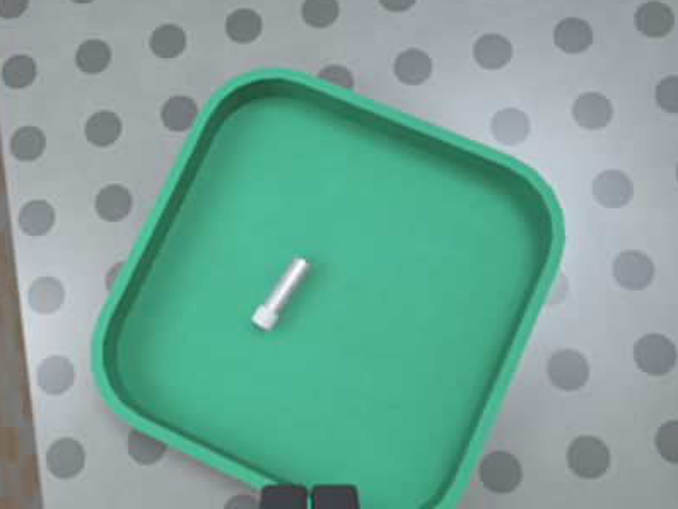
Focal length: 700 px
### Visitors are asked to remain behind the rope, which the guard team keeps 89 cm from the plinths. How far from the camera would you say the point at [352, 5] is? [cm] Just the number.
50

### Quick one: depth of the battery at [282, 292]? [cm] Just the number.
44.3

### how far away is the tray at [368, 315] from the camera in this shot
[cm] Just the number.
45.4

